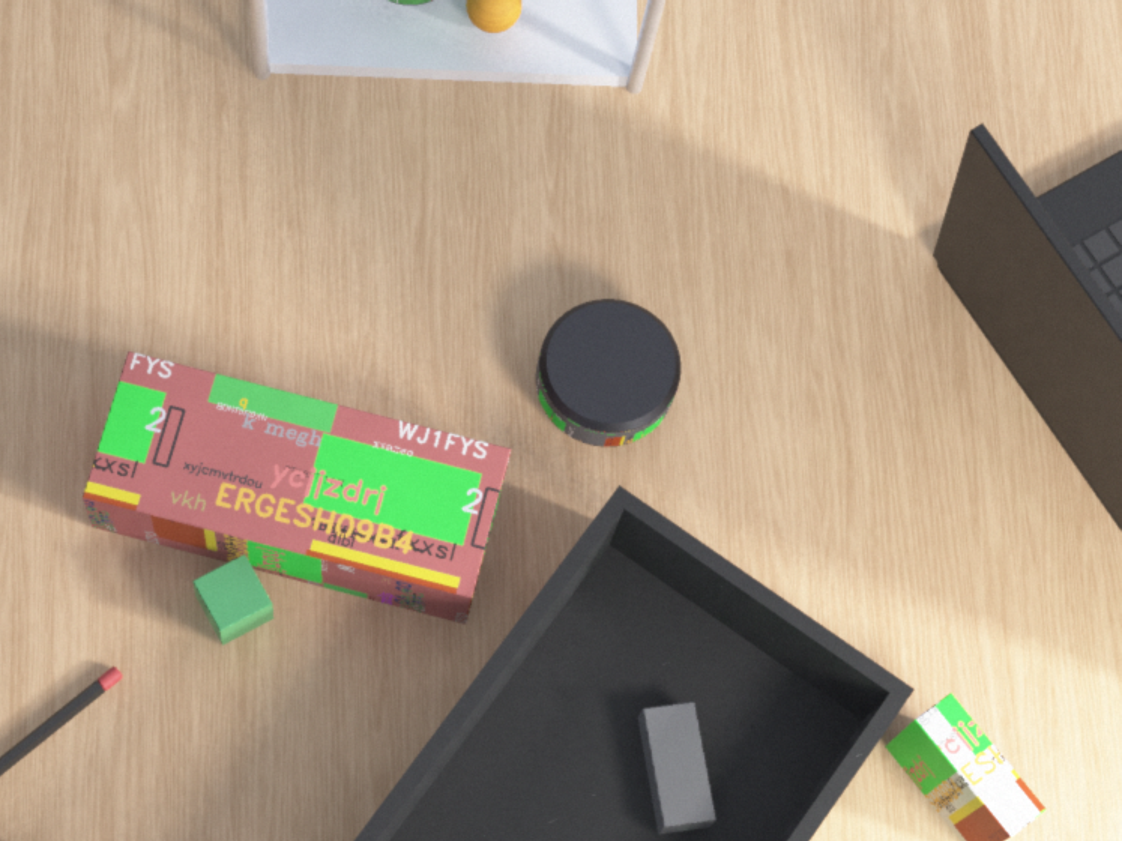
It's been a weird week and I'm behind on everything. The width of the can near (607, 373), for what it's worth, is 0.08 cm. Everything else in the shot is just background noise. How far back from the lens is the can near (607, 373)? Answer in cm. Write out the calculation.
0.08 cm can't be right, so I'll go by the picture.
Real size ≈ 8.2 cm
Opposite edges: (541, 351), (673, 394)
Size in the image = √((673 − 541)² + (394 − 351)²) = 139 px
Focal length ≈ 2380 px
Depth = focal length × real size ÷ size in the image = 2380 × 8.2 ÷ 139 = 140.4 cm
